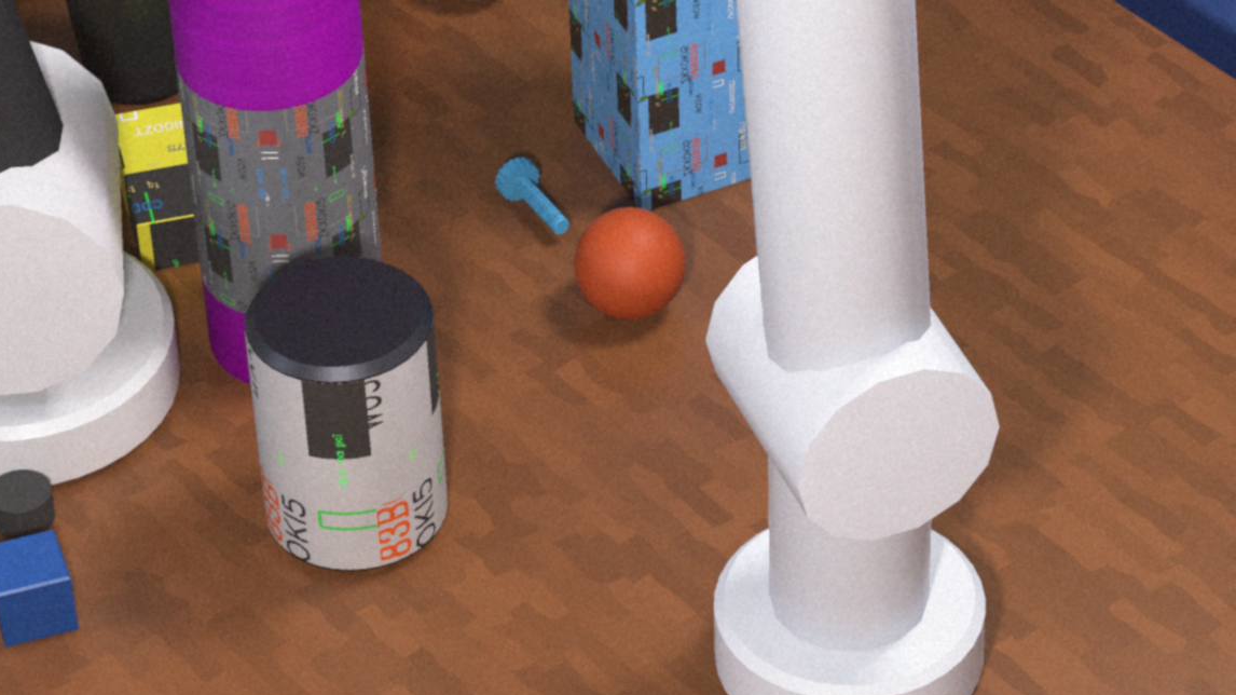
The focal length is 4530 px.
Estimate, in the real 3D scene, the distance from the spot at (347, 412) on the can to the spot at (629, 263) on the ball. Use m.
0.19

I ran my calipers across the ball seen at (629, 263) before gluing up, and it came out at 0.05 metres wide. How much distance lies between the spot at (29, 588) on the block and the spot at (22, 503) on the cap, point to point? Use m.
0.07

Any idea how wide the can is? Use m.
0.08

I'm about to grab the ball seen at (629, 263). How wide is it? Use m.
0.05

